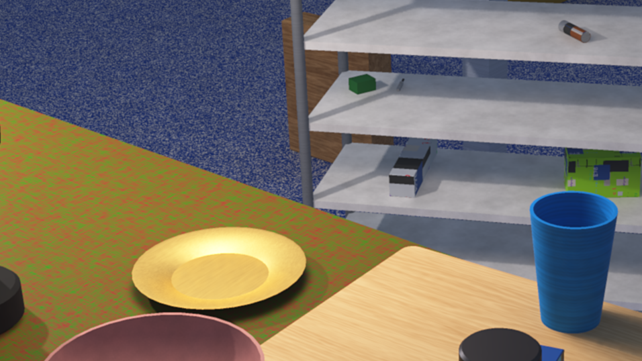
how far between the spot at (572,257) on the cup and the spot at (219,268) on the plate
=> 0.353 m
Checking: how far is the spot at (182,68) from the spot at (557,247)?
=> 2.737 m
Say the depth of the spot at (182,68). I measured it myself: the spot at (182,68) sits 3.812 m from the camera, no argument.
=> 3.812 m
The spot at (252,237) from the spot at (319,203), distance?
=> 0.96 m
